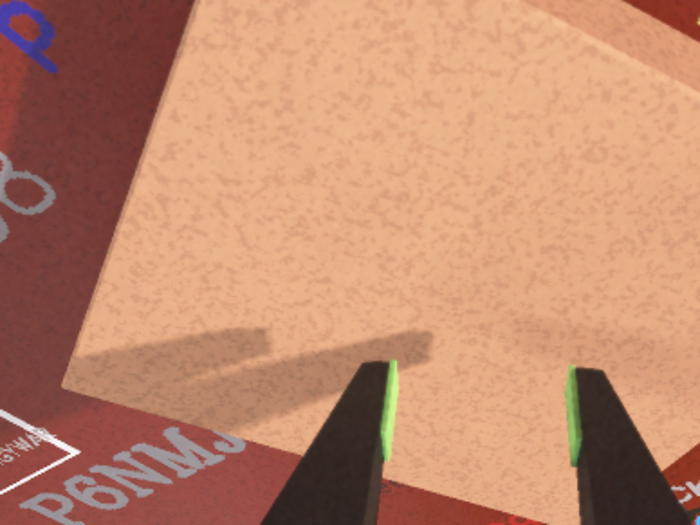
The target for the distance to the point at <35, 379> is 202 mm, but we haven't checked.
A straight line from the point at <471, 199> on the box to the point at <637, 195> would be 29 mm long.
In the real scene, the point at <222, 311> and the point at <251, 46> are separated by 61 mm, point to point.
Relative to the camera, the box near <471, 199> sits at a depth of 135 mm.
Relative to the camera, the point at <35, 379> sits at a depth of 224 mm.
